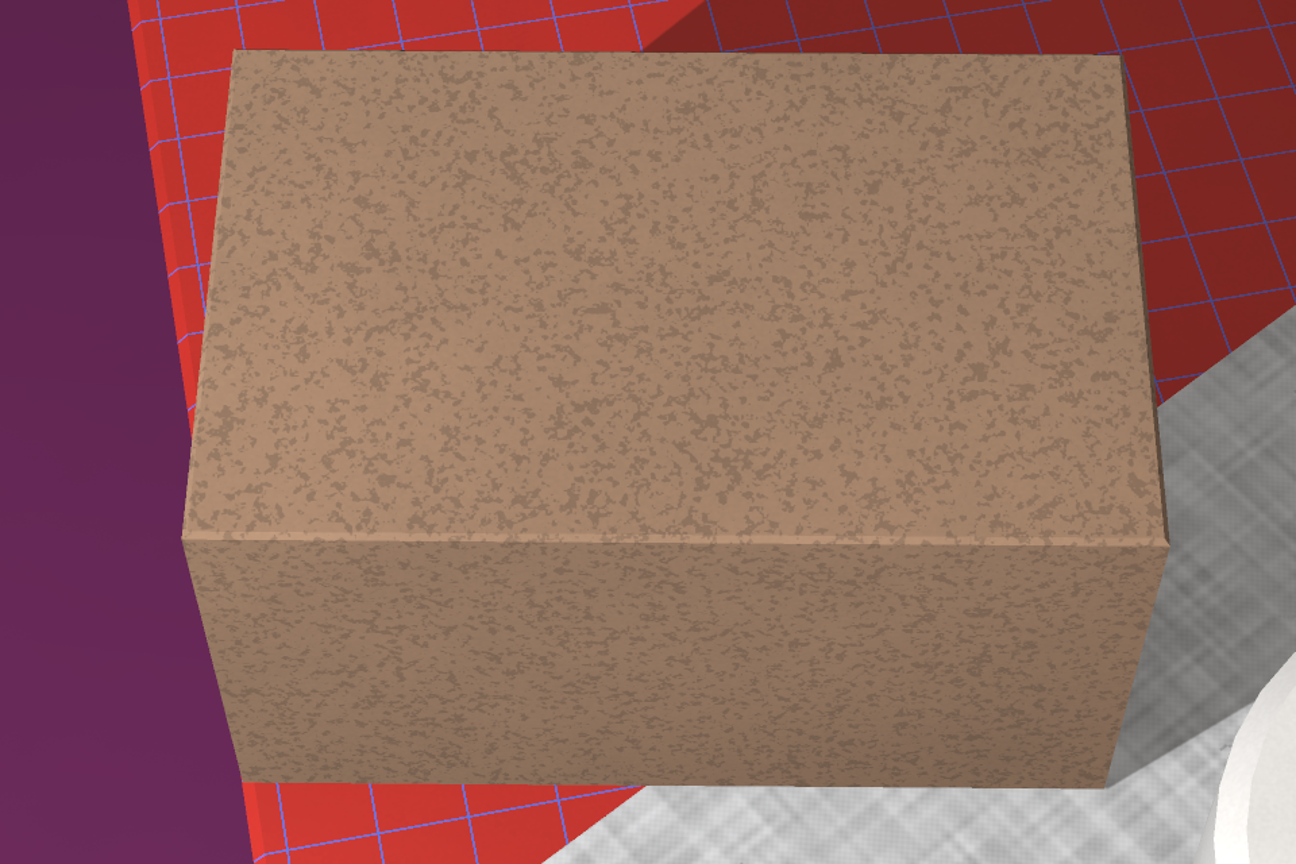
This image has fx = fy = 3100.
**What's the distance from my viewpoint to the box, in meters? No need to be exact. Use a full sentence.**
The scene depth at the box is 0.43 m.

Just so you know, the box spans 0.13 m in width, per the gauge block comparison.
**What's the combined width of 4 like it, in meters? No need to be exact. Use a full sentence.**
Going by the figure you gave, it's 0.52 m.

